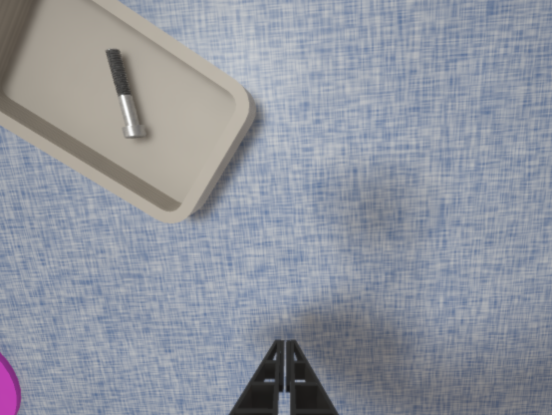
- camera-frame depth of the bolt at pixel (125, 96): 18 cm
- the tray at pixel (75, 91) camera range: 19 cm
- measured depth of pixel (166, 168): 20 cm
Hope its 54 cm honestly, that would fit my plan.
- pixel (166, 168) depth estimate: 20 cm
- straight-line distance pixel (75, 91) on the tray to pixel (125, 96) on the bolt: 4 cm
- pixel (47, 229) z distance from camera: 22 cm
